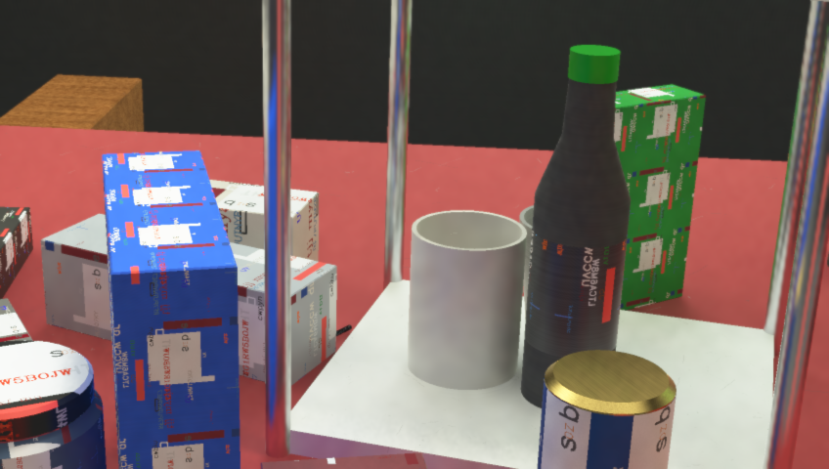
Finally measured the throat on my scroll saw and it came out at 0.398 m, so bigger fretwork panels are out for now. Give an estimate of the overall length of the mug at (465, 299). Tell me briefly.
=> It's 0.124 m long.
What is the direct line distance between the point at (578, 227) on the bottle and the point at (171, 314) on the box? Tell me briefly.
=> ~0.303 m
